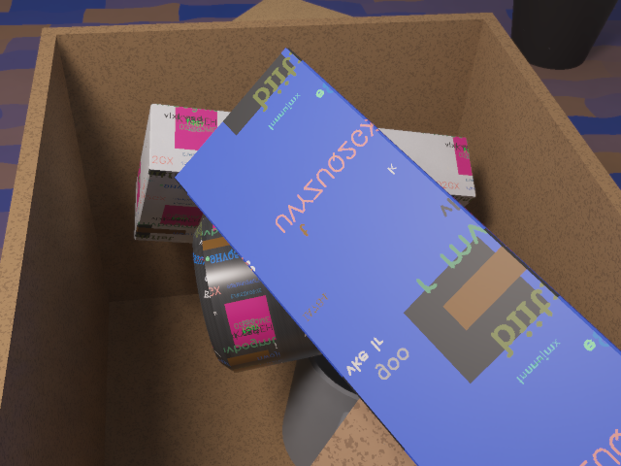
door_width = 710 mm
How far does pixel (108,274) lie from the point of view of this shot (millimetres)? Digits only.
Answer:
536
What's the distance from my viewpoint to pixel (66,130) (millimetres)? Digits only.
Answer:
416
